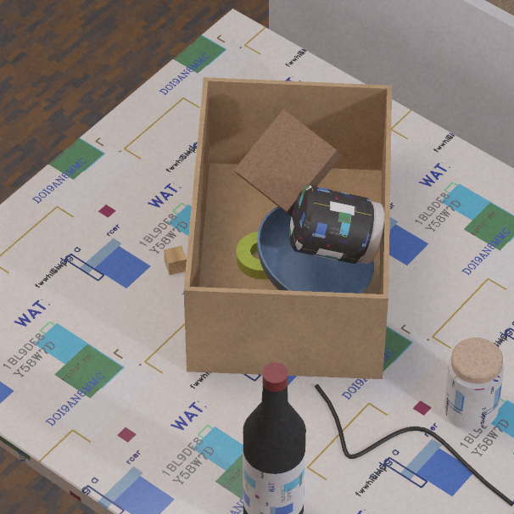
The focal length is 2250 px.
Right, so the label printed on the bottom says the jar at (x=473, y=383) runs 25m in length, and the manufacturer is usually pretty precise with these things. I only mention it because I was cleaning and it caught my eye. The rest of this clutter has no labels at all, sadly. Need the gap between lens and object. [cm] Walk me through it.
25m can't be right, so I'll go by the picture.
Physical size ≈ 12.6 cm
Opposite edges: (469, 428), (479, 337)
Size in pixels = √((479 − 469)² + (428 − 337)²) = 92 px
Distance from the camera = focal length × physical size ÷ size in pixels = 2250 × 12.6 ÷ 92 = 308.2 cm
